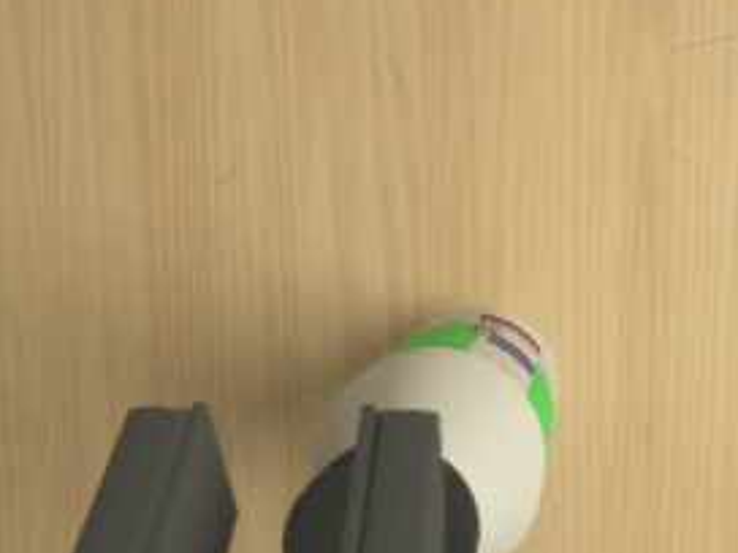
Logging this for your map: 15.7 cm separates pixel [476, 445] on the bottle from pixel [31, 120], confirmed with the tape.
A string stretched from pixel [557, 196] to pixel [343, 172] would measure 5 cm.
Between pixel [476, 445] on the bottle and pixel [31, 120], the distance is 15.7 cm.
